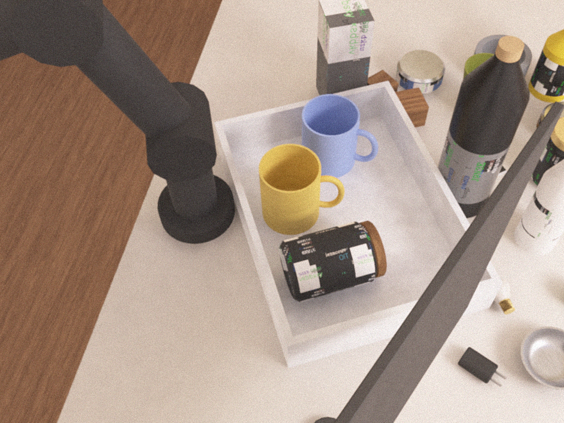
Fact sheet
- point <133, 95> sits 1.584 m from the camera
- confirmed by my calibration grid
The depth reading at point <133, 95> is 1.584 m.
